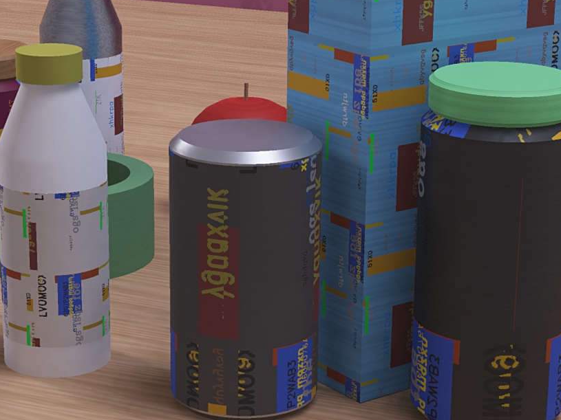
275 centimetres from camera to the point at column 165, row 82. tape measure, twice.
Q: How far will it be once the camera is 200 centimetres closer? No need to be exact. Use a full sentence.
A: Going by the figure you gave, it's 75 centimetres.
